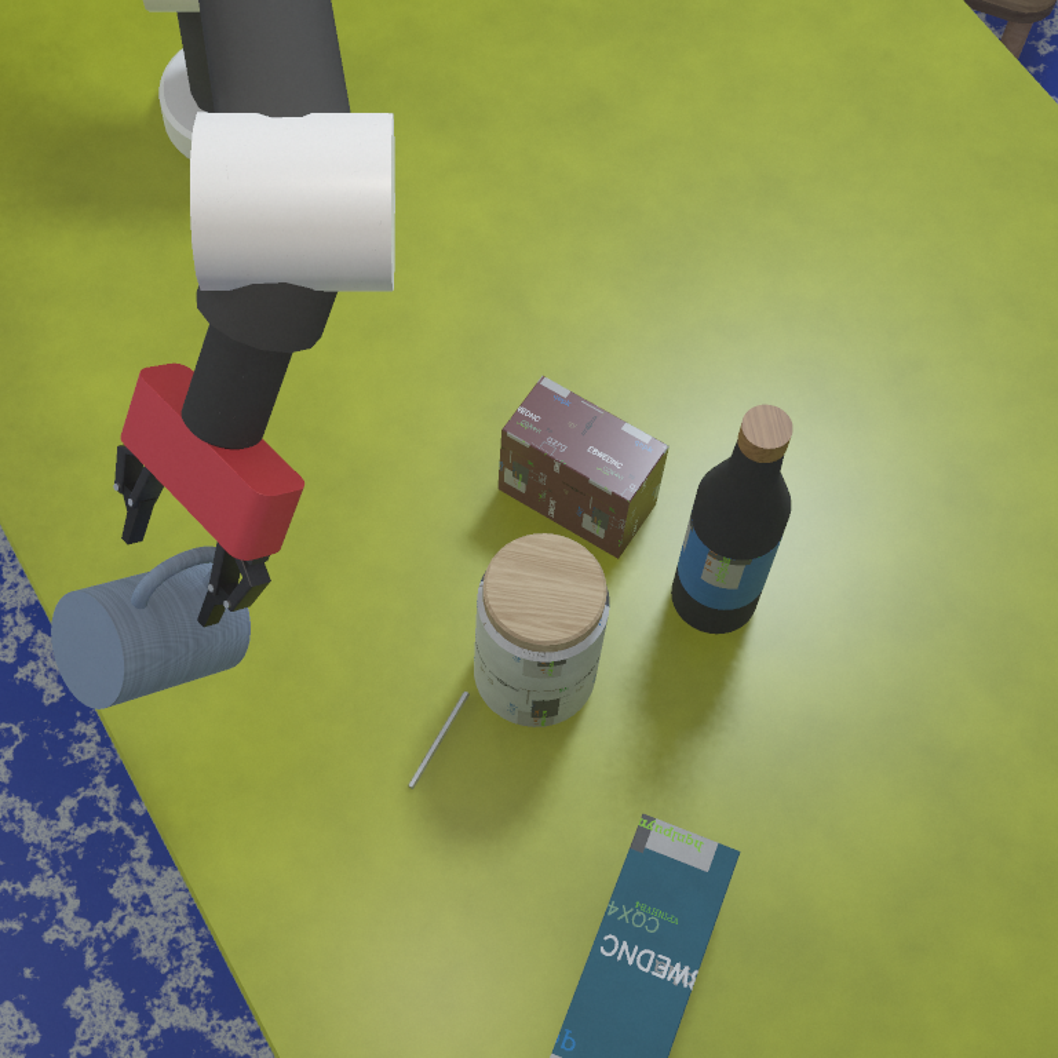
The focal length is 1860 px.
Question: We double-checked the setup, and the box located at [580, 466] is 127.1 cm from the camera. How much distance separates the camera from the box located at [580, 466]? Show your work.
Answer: Depth ≈ 127.1 cm (from the question)
No estimate is needed, so the answer is 127.1 cm.
